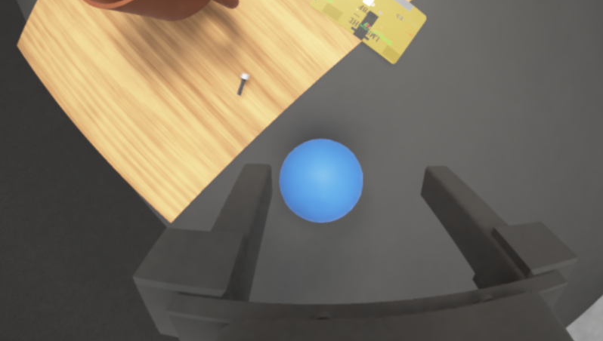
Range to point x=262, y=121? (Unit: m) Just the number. 0.238
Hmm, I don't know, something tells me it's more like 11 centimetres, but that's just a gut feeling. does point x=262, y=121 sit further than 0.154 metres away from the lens yes
